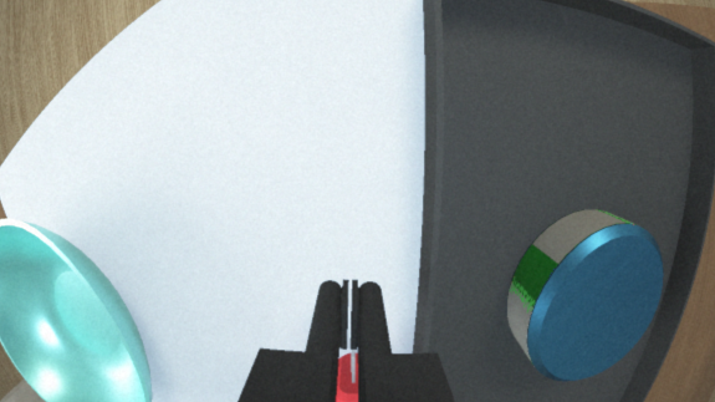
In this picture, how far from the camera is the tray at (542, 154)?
Approximately 0.142 m
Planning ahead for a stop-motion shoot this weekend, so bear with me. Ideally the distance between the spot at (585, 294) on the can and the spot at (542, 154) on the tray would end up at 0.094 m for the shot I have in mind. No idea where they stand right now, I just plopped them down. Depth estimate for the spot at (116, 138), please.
Approximately 0.146 m
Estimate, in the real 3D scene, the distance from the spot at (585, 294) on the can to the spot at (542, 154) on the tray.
Approximately 0.066 m
